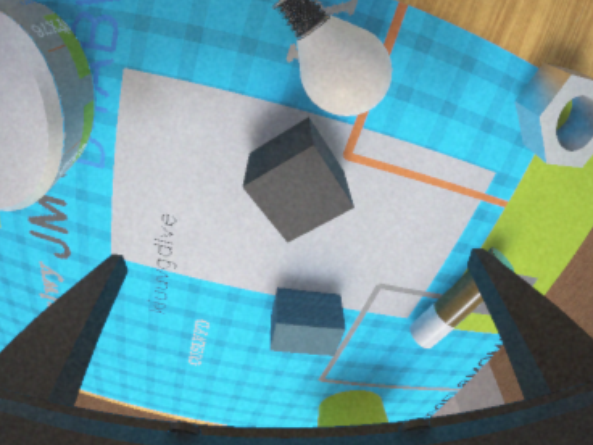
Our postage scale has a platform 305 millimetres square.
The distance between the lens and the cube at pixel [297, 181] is 130 millimetres.
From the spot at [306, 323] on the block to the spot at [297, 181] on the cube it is 79 millimetres.
